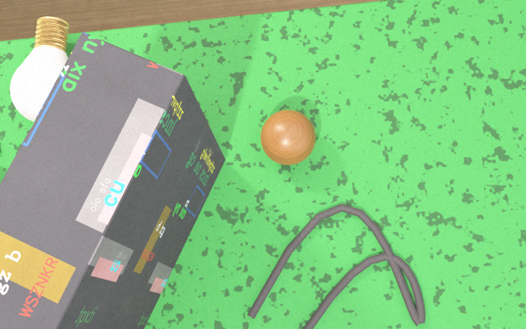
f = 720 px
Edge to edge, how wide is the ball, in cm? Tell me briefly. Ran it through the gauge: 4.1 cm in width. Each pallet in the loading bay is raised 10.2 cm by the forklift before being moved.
4.1 cm
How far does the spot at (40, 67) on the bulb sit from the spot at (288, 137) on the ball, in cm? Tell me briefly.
Straight line: 19.5 cm.
